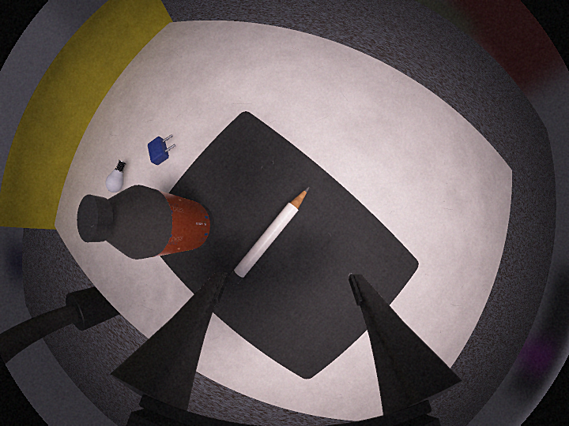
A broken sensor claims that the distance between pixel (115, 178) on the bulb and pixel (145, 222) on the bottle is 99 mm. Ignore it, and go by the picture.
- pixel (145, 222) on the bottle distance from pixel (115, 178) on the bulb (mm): 206
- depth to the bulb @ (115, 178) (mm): 225
